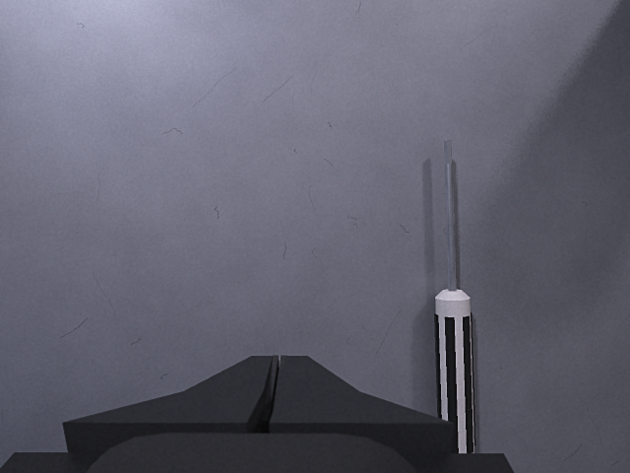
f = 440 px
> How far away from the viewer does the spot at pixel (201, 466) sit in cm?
roughly 6.1 cm
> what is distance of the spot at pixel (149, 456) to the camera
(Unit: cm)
roughly 6.3 cm
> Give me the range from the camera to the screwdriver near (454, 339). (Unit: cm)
roughly 18.2 cm
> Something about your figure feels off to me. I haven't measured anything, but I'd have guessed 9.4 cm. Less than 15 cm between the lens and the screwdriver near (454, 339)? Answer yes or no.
no
